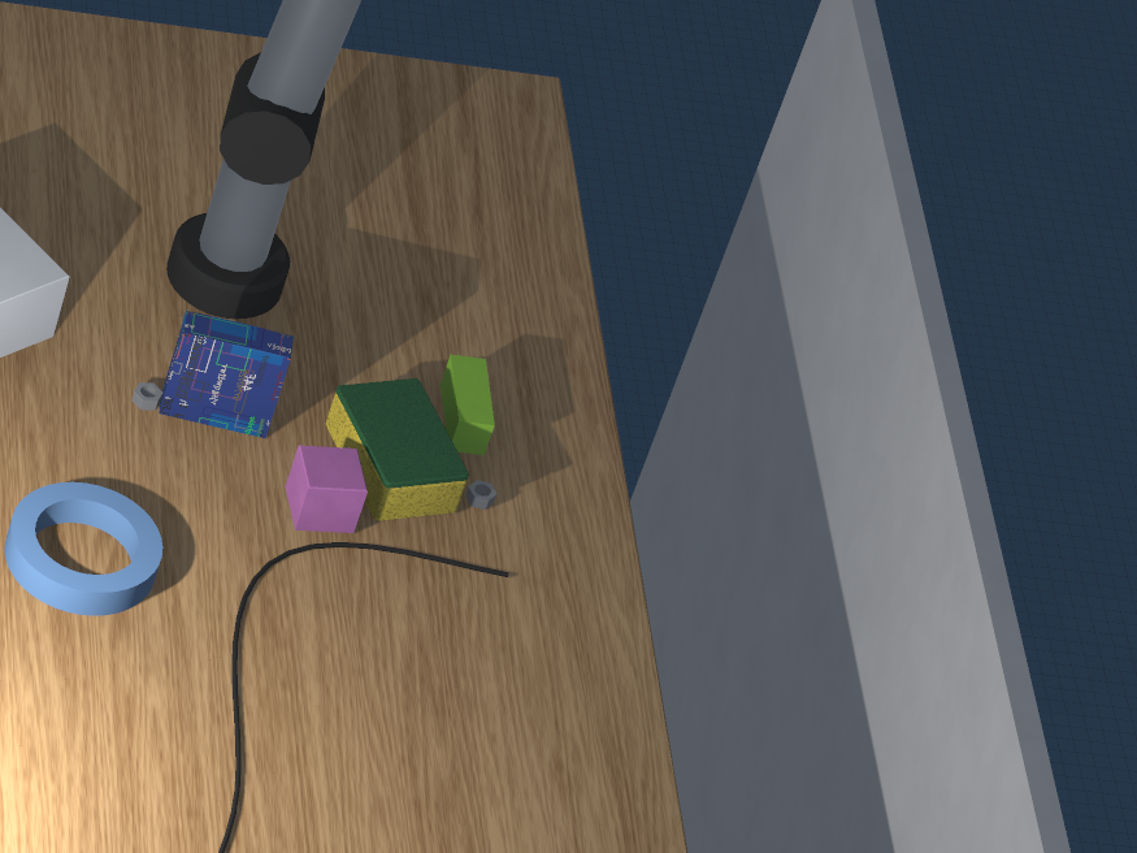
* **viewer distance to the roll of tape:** 3.95 m
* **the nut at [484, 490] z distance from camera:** 4.16 m
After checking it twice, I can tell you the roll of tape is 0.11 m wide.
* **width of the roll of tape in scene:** 0.11 m
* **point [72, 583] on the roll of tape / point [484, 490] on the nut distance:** 0.37 m
